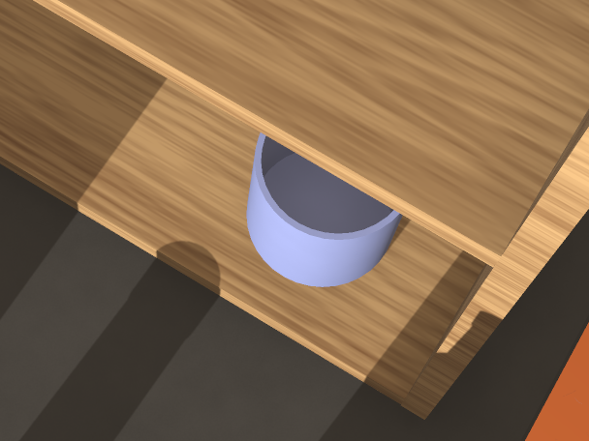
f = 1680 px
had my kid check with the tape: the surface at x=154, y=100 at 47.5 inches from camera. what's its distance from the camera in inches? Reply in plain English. It's 47.5 inches, as stated.
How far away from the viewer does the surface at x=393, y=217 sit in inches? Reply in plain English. The depth is 42.3 inches.
